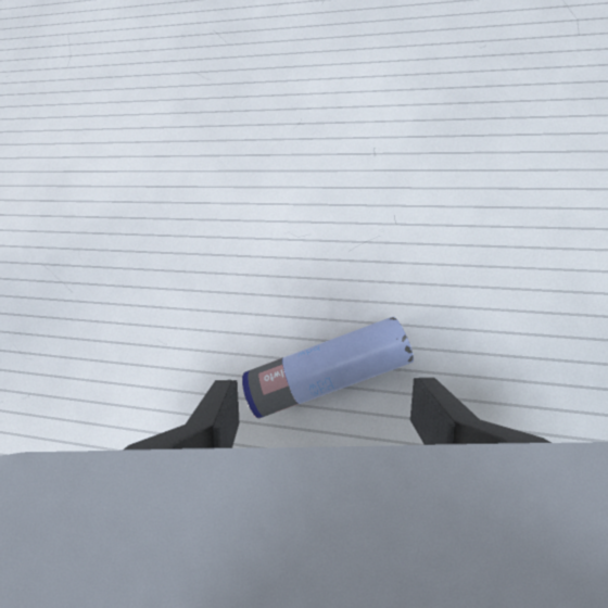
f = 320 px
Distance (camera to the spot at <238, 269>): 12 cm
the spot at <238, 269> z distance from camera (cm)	12
